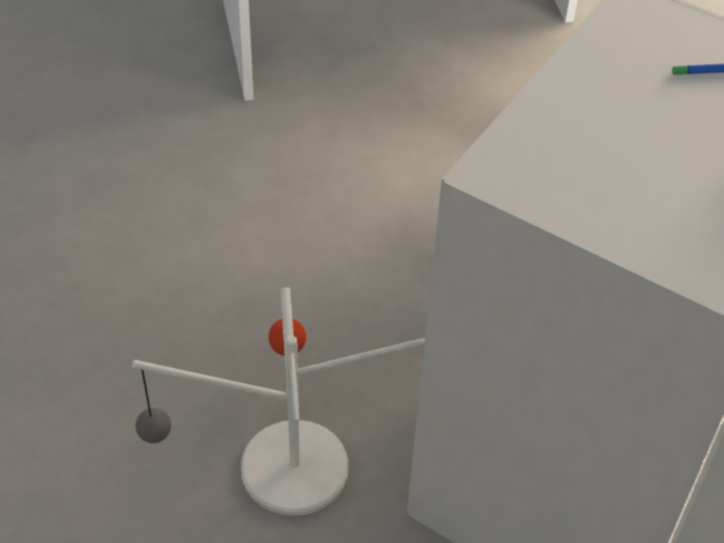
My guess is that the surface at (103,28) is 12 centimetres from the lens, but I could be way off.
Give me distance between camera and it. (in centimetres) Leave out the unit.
203

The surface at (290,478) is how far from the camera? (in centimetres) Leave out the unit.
147

